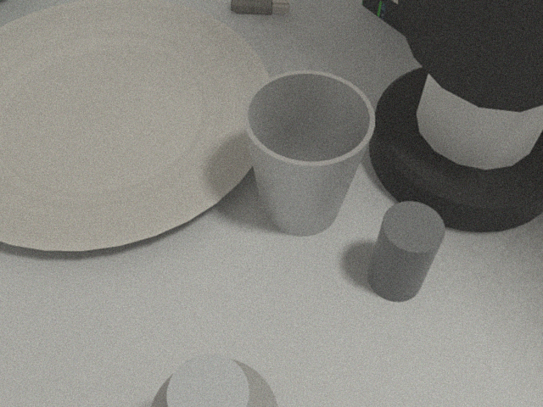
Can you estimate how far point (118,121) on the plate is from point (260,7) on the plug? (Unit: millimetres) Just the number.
170
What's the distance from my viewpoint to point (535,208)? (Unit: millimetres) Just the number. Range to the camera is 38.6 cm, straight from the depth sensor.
386
